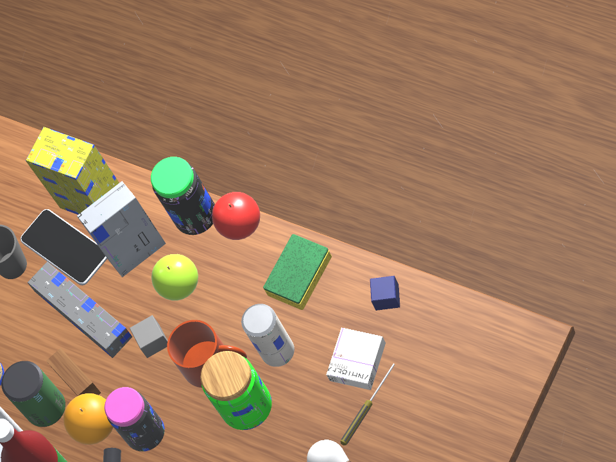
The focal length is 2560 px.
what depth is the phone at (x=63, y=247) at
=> 4.07m
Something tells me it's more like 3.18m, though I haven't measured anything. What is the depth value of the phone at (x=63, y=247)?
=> 4.07m
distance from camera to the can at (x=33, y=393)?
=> 3.85m
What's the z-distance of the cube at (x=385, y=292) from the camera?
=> 3.88m
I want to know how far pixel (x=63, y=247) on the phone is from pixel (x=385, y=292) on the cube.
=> 0.54m
